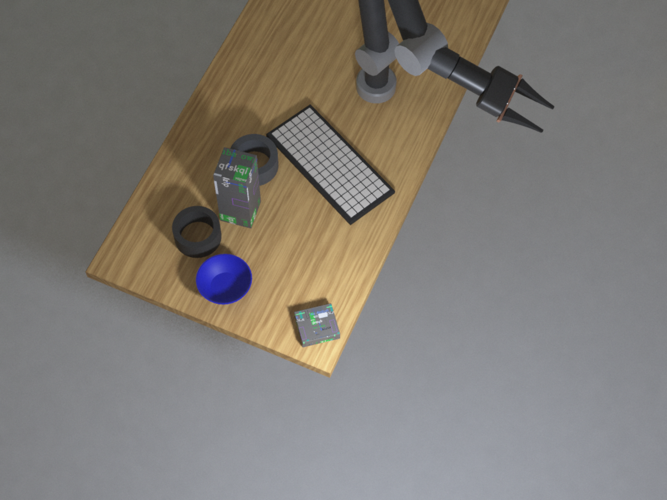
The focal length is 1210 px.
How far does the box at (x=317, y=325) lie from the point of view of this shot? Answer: About 2.54 m
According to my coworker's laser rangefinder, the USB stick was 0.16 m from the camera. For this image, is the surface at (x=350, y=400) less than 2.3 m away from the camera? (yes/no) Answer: No
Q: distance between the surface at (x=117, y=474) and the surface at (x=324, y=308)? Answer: About 0.9 m
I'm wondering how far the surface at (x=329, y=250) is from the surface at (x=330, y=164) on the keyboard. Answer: About 0.21 m
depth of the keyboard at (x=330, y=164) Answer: About 2.74 m
